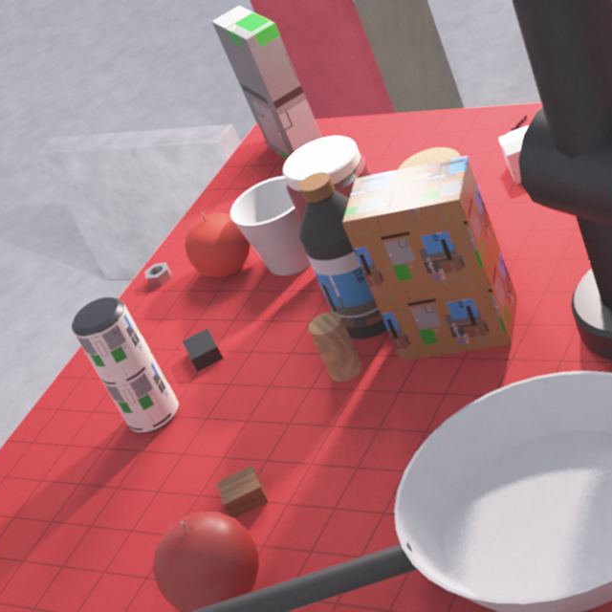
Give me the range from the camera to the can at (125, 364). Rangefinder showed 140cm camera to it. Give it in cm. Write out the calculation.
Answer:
Depth ≈ 140.0 cm (from the question)
So the depth is 140.0 cm.
